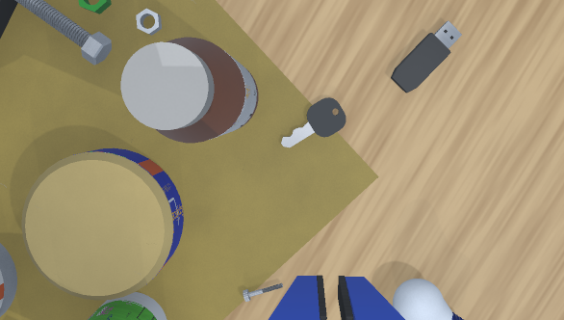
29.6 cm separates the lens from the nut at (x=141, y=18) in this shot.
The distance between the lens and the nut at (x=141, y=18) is 29.6 cm.
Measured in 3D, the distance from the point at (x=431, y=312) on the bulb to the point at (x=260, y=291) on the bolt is 9.9 cm.
